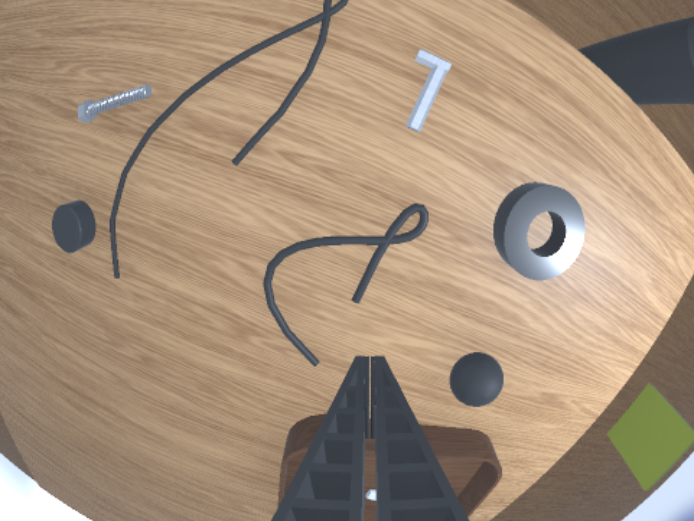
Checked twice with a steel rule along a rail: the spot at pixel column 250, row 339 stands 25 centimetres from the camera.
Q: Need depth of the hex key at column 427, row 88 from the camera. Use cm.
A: around 18 centimetres
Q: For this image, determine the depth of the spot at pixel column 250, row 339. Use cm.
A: 25 centimetres
